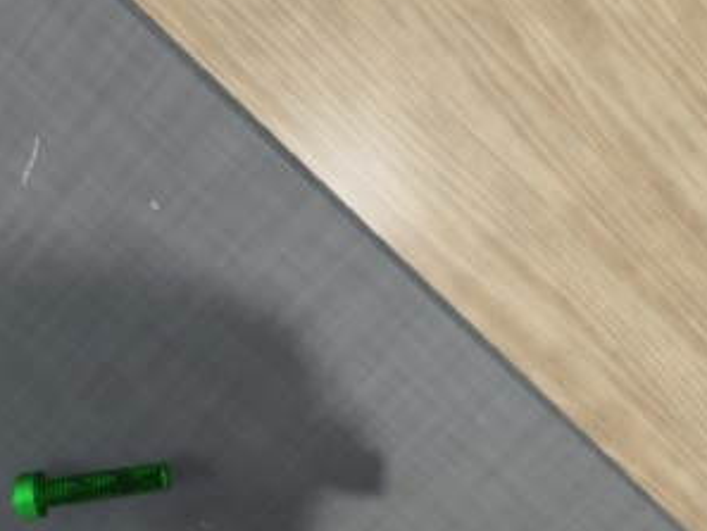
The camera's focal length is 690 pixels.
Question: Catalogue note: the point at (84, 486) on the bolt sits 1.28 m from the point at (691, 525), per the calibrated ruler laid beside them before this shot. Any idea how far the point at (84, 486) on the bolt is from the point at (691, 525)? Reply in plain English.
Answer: The direct distance between the point at (84, 486) on the bolt and the point at (691, 525) works out to 1.28 m.

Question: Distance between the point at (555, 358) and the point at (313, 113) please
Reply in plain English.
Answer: As the crow flies, the point at (555, 358) to the point at (313, 113) is 0.52 m.

